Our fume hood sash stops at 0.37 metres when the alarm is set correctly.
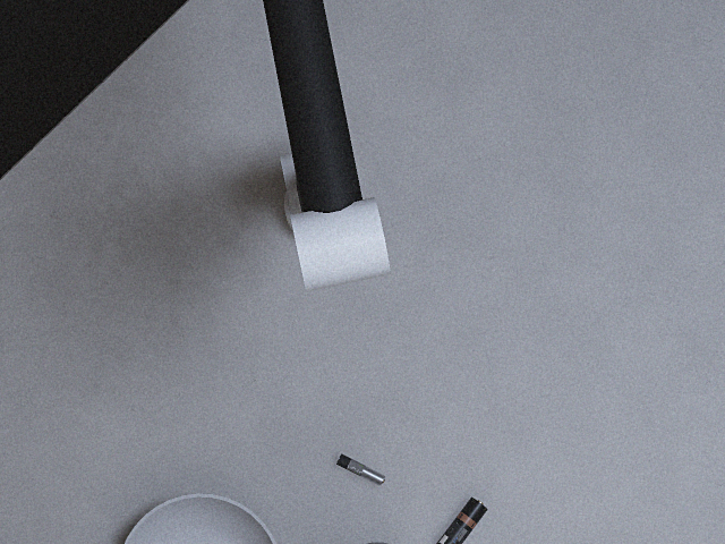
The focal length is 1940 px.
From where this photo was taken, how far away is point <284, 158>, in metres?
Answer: Estimated at 1.61 metres.
